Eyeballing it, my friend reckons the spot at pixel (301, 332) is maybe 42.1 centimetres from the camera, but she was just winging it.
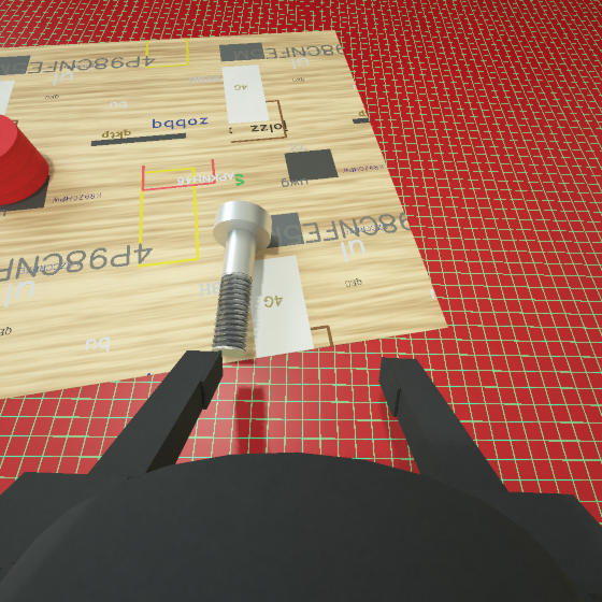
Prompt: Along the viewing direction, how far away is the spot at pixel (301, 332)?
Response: Approximately 20.6 centimetres

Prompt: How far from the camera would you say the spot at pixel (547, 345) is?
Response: Approximately 21 centimetres

